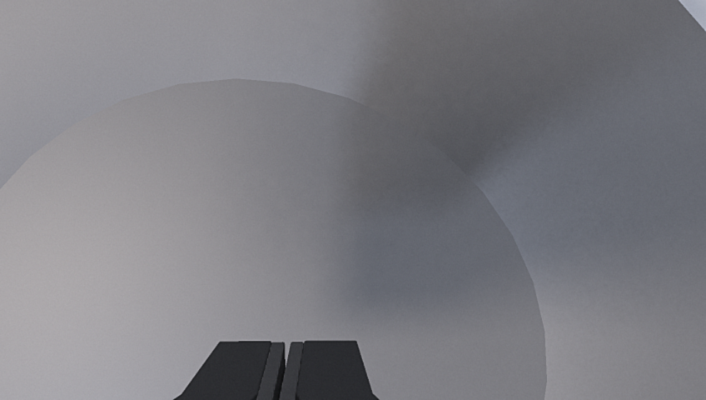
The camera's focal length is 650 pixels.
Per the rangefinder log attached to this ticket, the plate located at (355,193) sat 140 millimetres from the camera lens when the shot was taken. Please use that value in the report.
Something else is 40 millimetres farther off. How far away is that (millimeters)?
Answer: 180 millimetres
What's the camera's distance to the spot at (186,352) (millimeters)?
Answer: 145 millimetres
